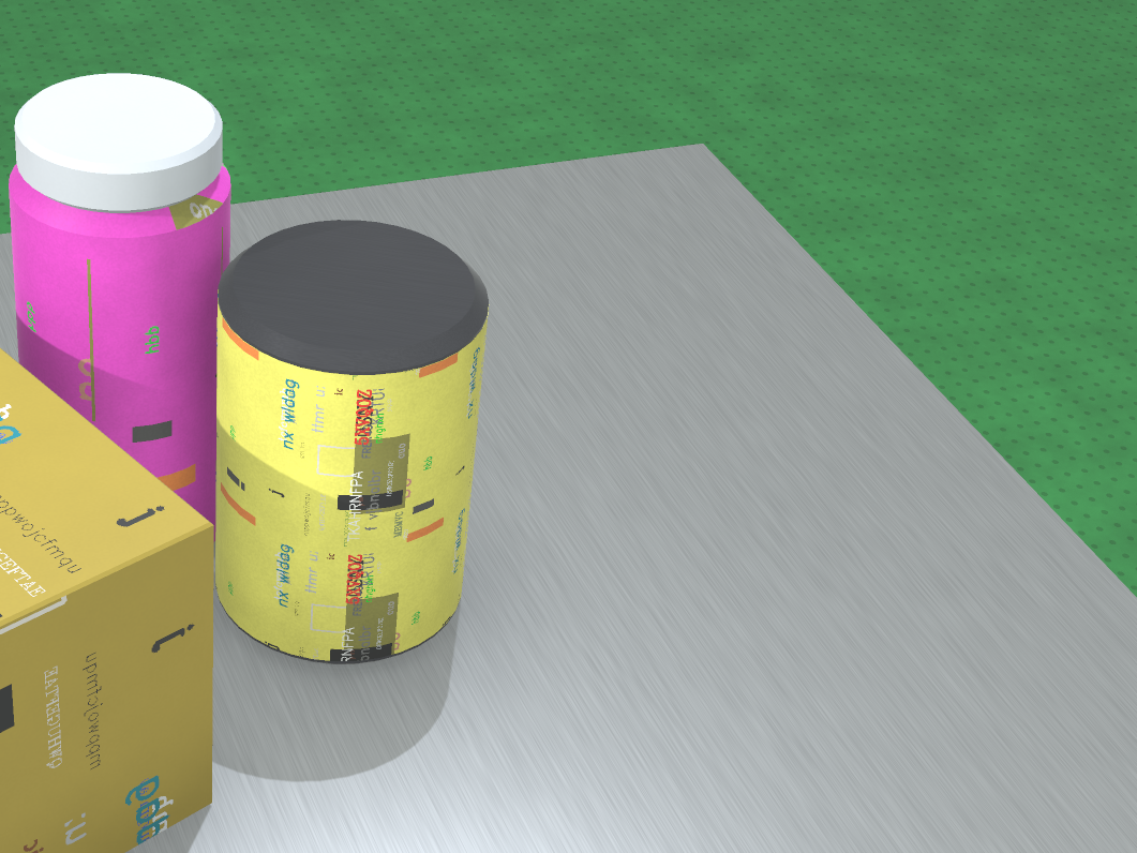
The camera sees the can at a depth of 55.7 centimetres.
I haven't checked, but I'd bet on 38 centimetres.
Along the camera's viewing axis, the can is 55.7 centimetres out.
